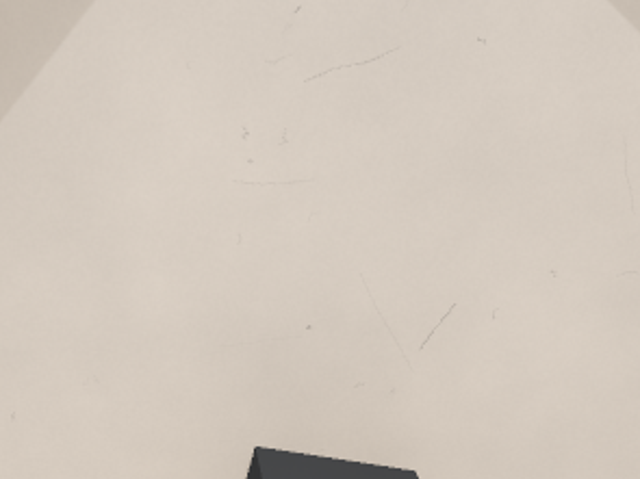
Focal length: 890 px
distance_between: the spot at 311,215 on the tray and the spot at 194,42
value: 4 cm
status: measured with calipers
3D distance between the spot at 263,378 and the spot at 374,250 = 3 cm.
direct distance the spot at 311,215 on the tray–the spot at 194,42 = 4 cm.
